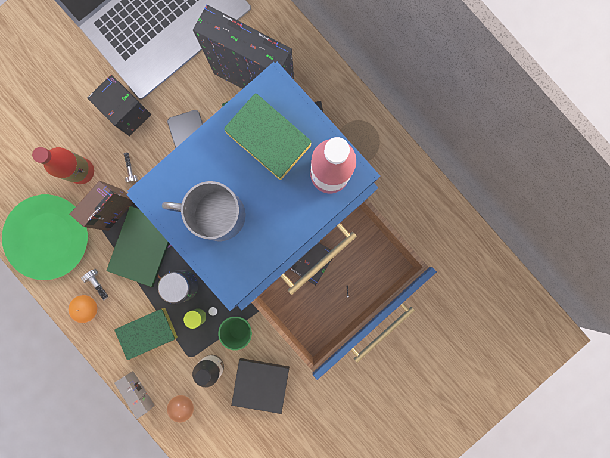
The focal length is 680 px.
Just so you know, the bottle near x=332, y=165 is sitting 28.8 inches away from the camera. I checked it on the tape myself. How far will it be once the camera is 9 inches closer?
Going by the figure you gave, it's 19.8 inches.
